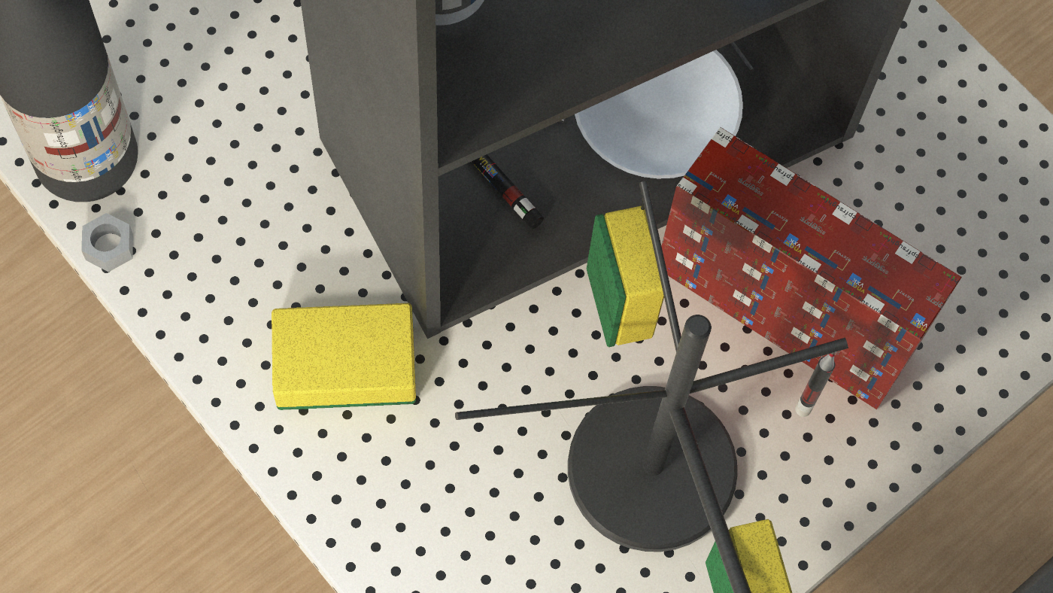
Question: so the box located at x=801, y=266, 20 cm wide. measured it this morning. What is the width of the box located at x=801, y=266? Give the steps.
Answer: Physical span = 20.0 cm, as given
Answer: 20.0 cm
